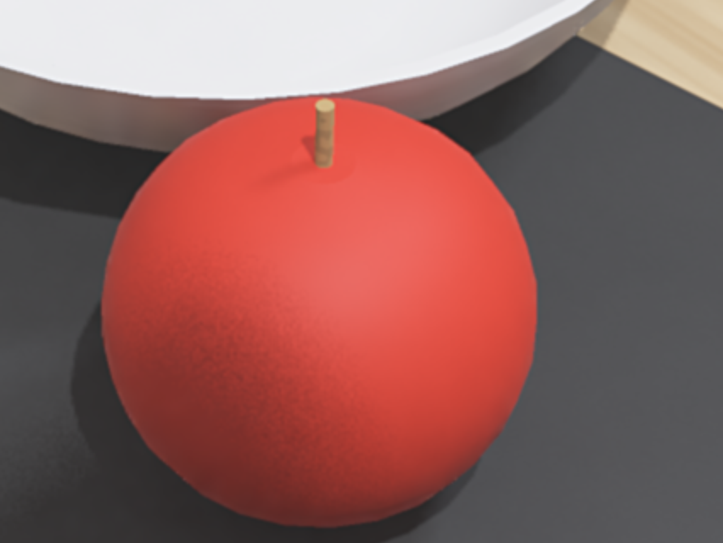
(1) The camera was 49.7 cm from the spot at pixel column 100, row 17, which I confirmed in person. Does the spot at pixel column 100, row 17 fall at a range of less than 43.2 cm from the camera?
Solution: No.
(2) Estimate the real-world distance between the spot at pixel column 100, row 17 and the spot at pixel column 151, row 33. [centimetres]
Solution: 0.9 cm.
